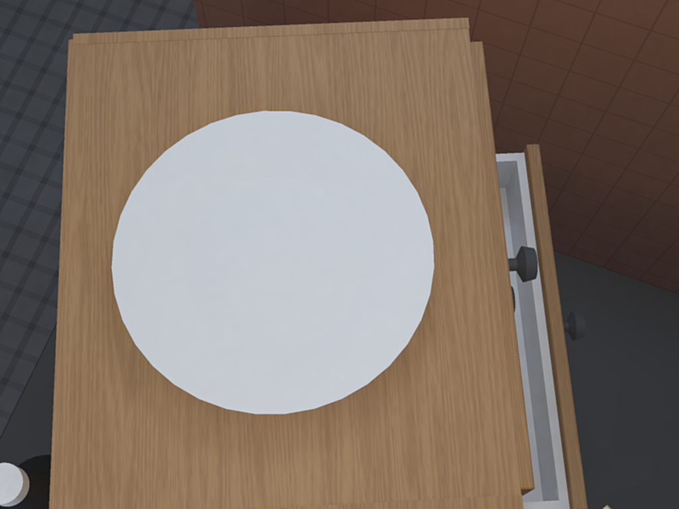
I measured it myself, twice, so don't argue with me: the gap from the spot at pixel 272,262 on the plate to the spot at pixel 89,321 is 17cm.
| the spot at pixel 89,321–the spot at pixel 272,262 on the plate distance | 17cm |
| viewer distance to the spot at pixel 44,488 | 102.3cm |
